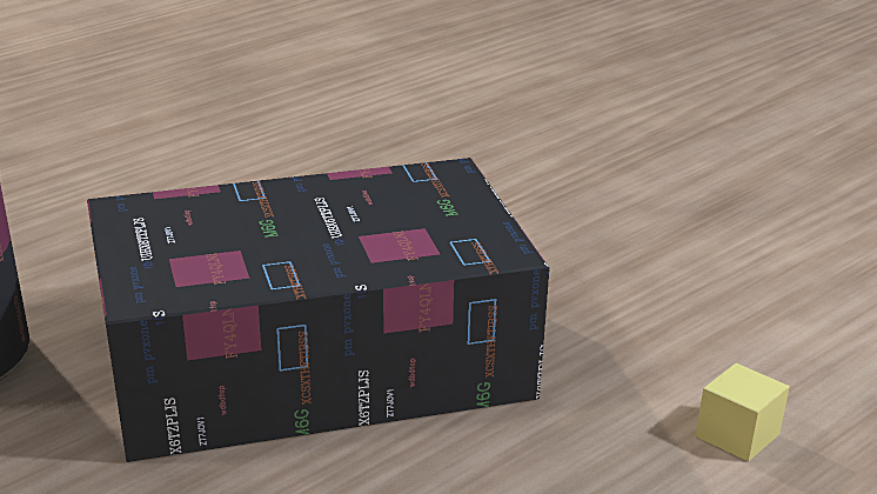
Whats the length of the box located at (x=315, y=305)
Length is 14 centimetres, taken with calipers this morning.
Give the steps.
Real size = 14.0 cm (given)
Answer: 14.0 cm
